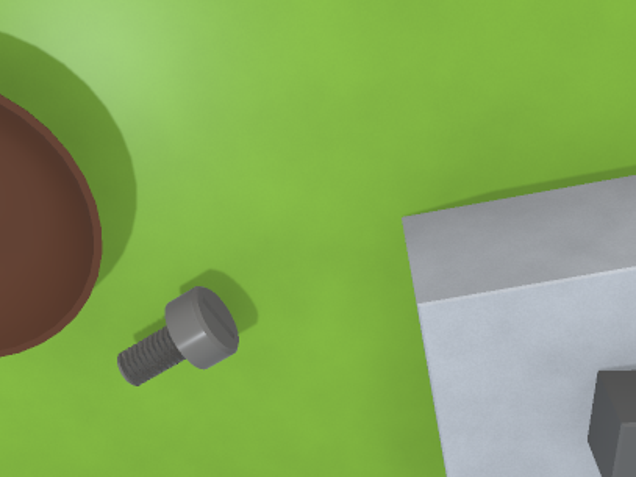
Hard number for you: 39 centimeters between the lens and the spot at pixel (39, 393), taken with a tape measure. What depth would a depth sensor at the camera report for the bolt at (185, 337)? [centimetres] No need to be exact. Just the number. 34
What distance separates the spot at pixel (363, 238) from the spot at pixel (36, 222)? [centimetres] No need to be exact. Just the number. 12
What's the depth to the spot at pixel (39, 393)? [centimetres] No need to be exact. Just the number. 39
